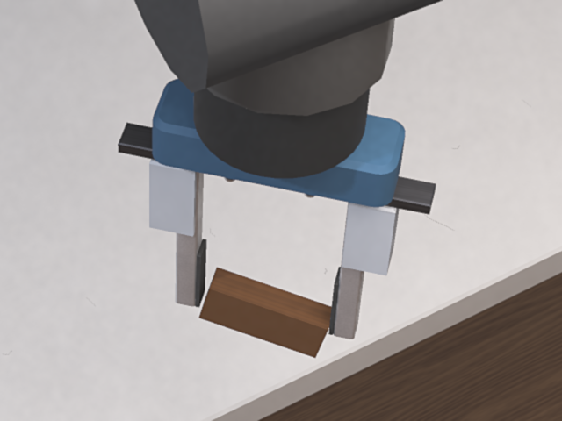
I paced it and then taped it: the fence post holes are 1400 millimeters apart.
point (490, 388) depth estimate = 1827 millimeters
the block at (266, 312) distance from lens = 869 millimeters
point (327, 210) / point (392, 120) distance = 389 millimeters
